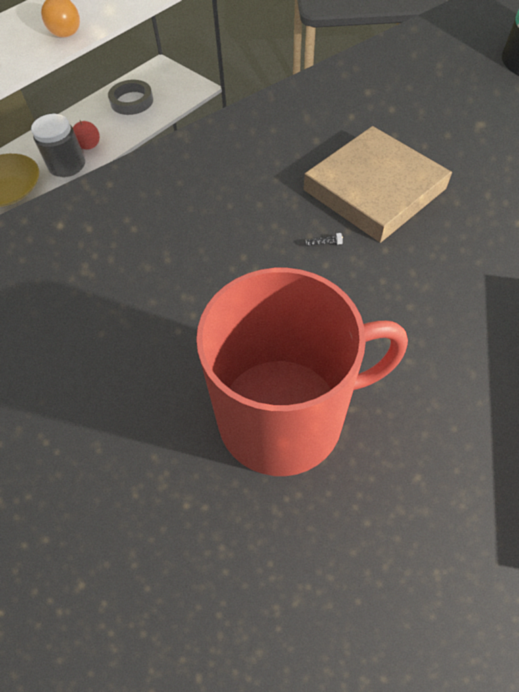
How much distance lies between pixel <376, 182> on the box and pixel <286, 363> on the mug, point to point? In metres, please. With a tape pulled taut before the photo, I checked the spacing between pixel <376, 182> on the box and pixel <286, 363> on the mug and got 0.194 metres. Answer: 0.194 metres.
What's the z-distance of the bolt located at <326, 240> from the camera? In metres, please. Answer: 0.439 metres.
